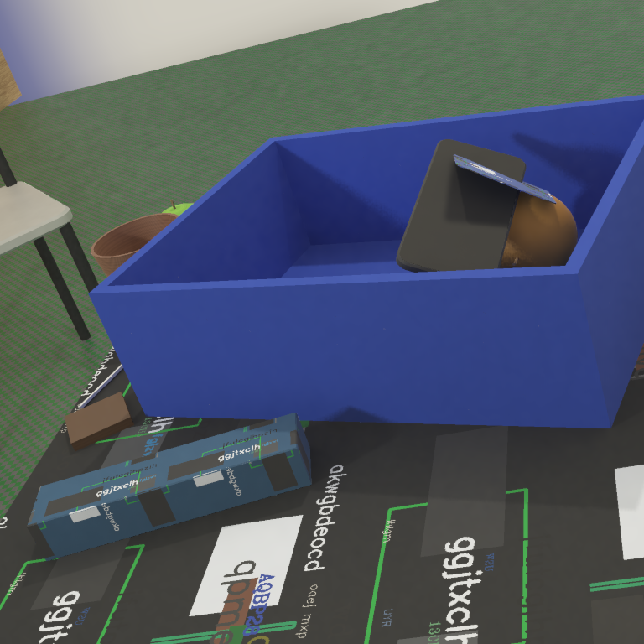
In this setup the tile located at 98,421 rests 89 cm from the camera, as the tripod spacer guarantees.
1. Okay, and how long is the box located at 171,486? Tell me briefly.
20 cm end to end.
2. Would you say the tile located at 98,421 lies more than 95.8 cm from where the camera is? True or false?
false
